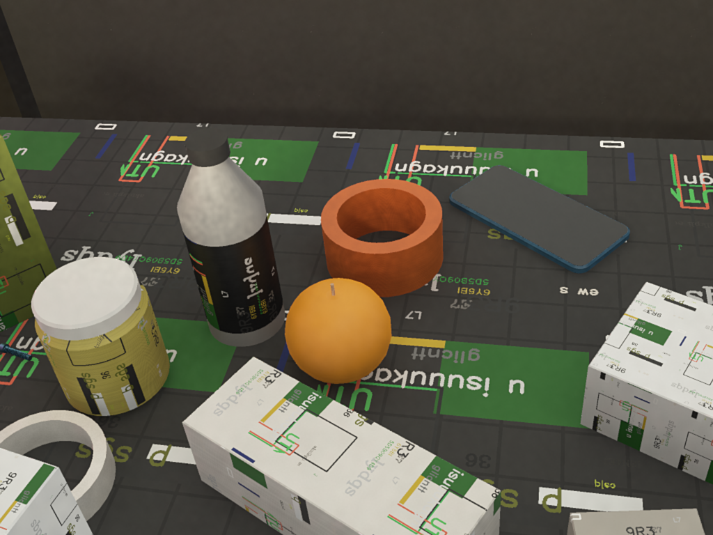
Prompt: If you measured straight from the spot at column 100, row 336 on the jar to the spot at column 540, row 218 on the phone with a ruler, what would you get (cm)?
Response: 39.6cm

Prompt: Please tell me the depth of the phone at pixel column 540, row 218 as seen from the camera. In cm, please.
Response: 77.8cm

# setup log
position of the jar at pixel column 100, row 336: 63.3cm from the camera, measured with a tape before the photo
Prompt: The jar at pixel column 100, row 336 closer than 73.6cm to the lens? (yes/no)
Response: yes

